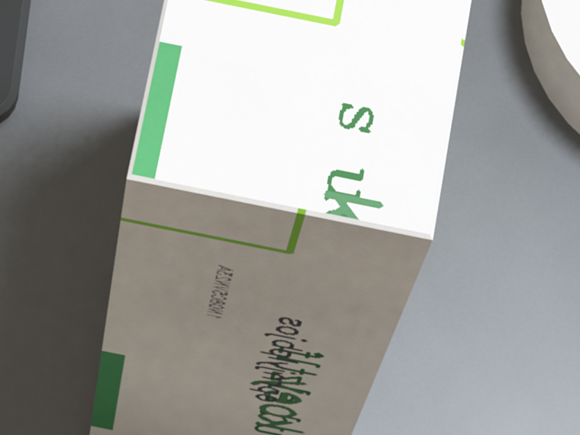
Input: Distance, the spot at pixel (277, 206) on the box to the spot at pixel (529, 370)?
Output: 18.9 centimetres
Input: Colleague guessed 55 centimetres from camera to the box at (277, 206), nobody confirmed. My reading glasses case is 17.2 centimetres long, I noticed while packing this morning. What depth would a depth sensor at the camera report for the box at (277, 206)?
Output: 54.2 centimetres
